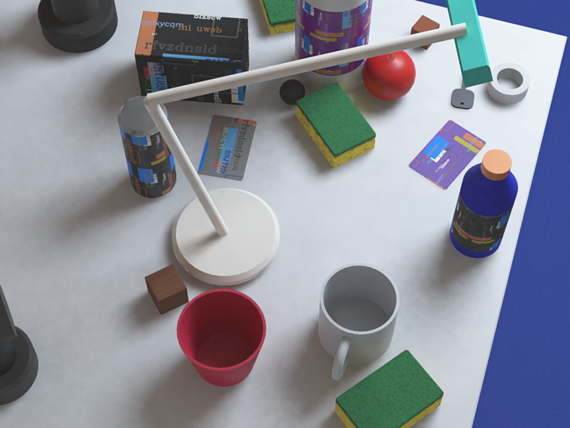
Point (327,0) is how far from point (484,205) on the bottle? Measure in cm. 28.2 cm
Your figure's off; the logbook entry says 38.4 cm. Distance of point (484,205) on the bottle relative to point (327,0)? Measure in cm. 38.4 cm
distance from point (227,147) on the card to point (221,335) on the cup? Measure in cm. 33.1 cm
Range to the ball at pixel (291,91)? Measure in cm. 187.1 cm
